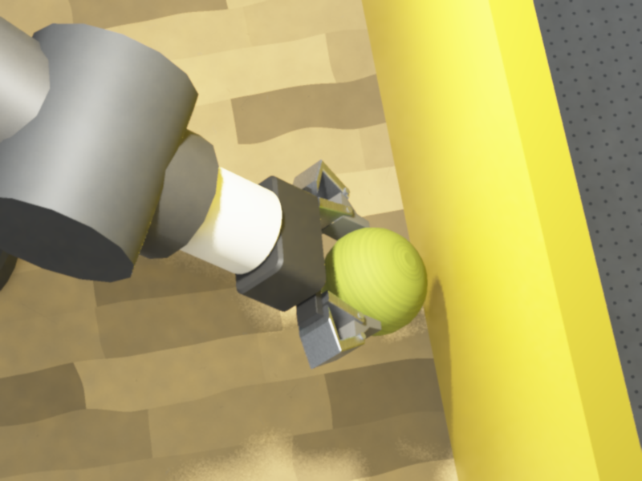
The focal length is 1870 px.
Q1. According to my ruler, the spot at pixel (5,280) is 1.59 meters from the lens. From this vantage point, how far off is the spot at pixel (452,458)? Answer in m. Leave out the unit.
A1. 1.534

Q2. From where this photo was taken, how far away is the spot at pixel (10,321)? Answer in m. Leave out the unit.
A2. 1.587

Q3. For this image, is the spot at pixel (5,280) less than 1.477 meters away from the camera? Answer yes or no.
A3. No.

